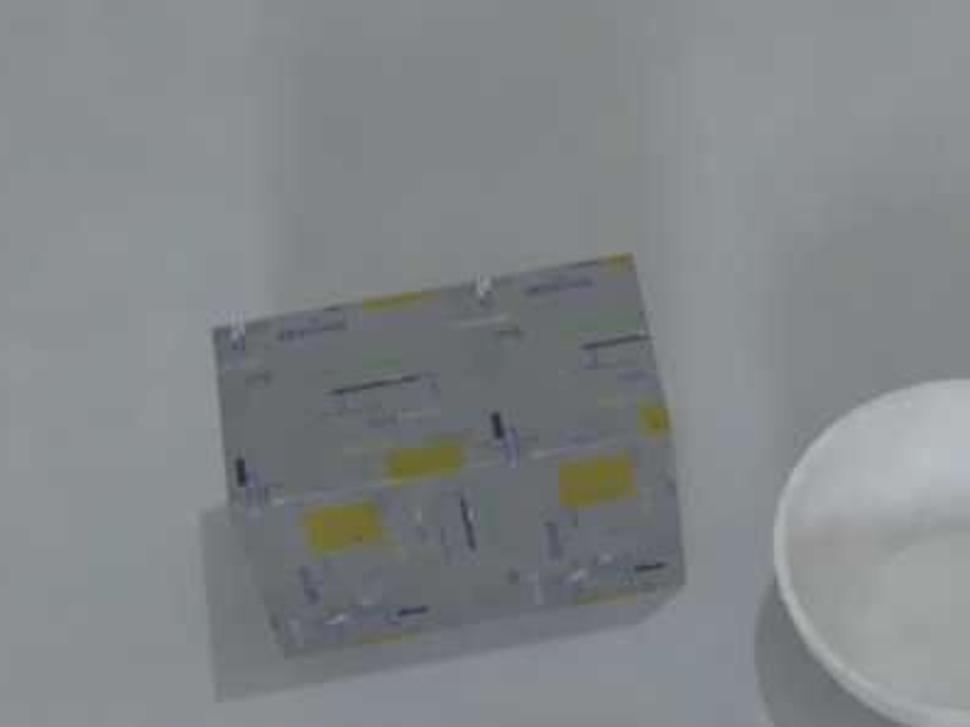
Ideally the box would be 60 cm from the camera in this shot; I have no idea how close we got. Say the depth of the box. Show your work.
Actual size ≈ 11.8 cm
Edges: (229, 496), (668, 418)
Size in the image = √((668 − 229)² + (496 − 418)²) = 446 px
Focal length ≈ 2360 px
Distance from the camera = focal length × actual size / size in the image = 2360 × 11.8 / 446 = 62.4 cm
